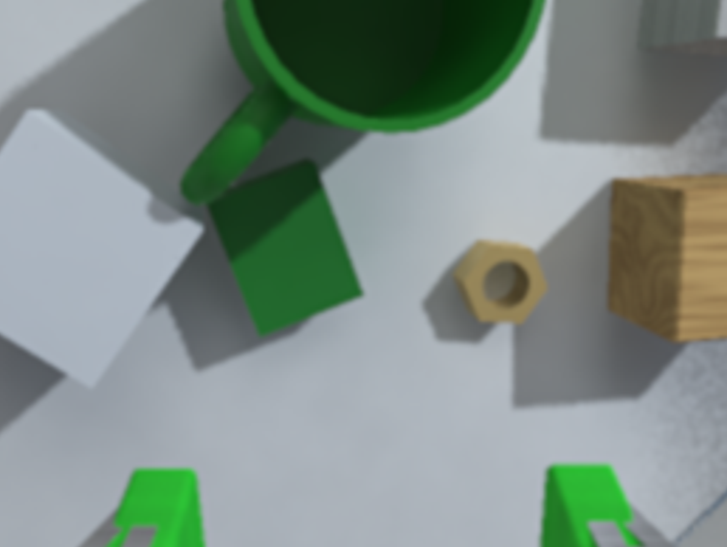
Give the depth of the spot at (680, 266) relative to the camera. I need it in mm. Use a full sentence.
Relative to the camera, the spot at (680, 266) sits at a depth of 259 millimetres.
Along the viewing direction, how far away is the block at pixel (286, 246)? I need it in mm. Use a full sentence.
The block at pixel (286, 246) sits 260 millimetres from the camera.
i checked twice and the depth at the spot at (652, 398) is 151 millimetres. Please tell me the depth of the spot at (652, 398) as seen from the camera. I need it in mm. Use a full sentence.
The depth of the spot at (652, 398) is 151 millimetres.
